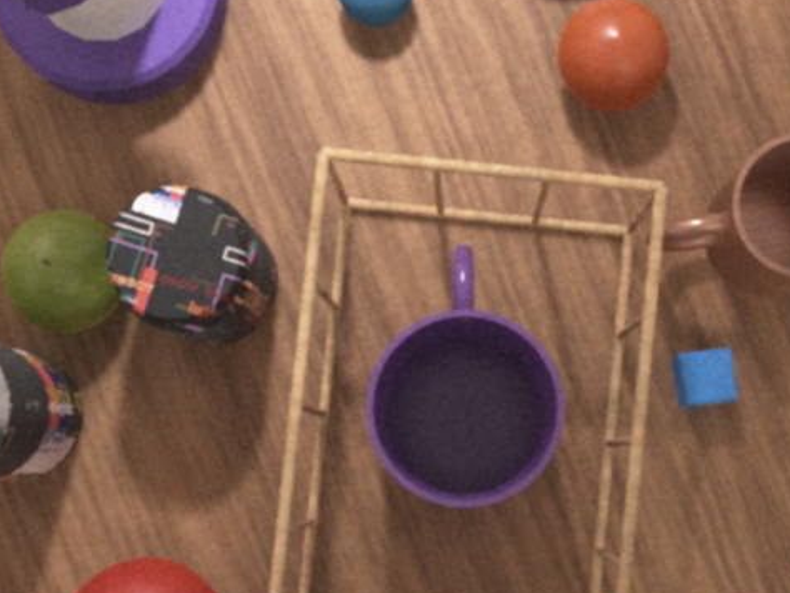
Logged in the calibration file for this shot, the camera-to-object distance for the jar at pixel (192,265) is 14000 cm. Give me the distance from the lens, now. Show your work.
14000 cm can't be right, so I'll go by the picture.
True size ~ 6.4 cm
Edges: (162, 328), (225, 202)
Apparent size = sqrt((225 - 162)**2 + (328 - 202)**2) = 141 px
Focal length ~ 1350 px
Distance = focal length * true size / apparent size = 1350 * 6.4 / 141 = 61.3 cm
